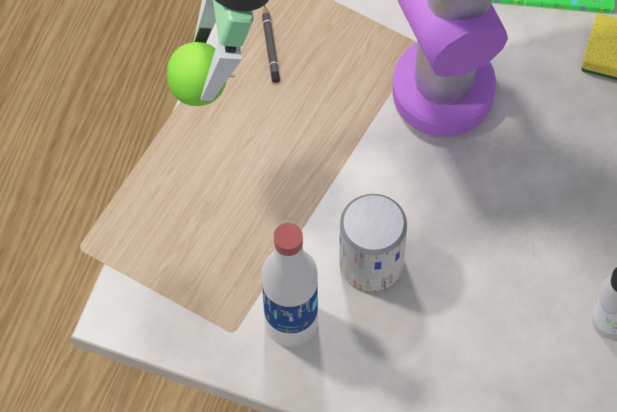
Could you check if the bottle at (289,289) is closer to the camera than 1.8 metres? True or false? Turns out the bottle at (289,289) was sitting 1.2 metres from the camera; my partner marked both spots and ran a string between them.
True
